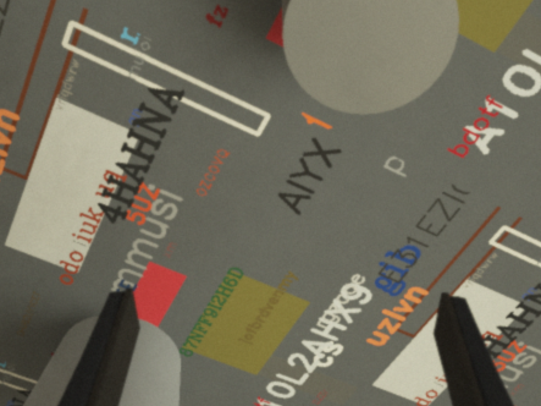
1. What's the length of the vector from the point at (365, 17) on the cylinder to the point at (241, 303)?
140 millimetres
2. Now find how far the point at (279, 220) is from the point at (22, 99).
99 millimetres
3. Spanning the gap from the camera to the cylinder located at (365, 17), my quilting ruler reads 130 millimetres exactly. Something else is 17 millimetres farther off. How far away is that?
147 millimetres
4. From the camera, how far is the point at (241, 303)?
232 millimetres
